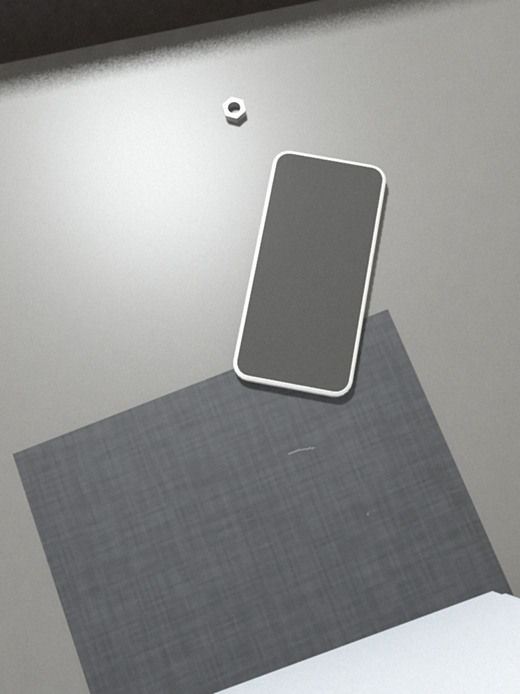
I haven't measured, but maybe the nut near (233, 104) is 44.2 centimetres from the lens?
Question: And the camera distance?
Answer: 49.8 centimetres

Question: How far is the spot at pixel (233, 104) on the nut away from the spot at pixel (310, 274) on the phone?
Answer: 12.5 centimetres

